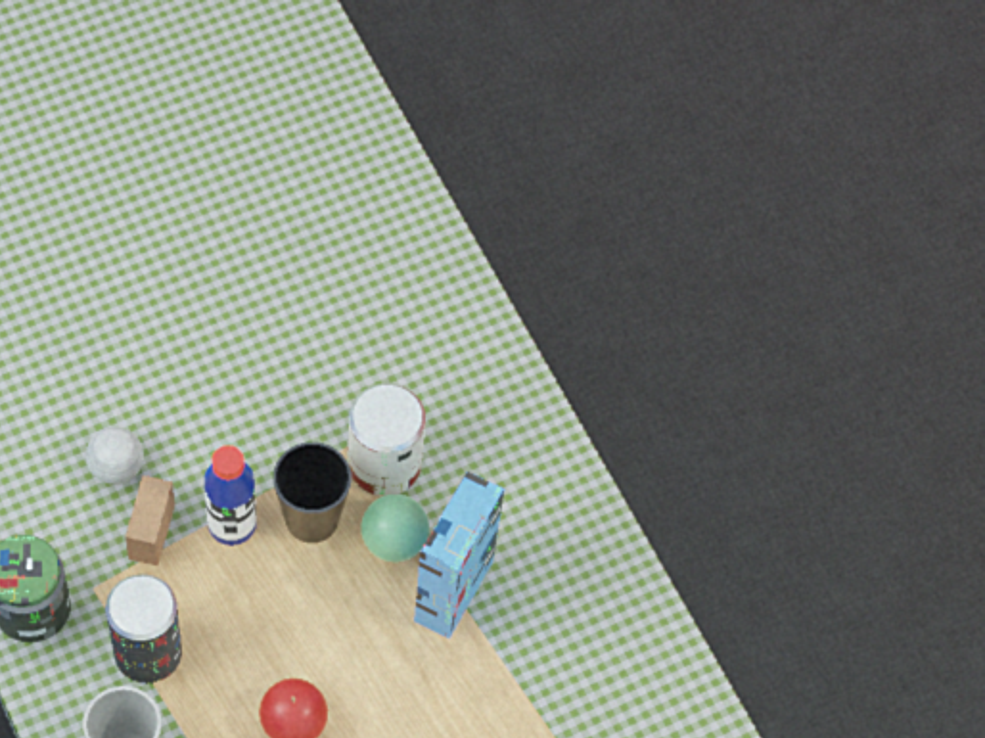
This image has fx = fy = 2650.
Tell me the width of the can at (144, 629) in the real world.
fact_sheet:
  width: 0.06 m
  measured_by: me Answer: 0.06 m.
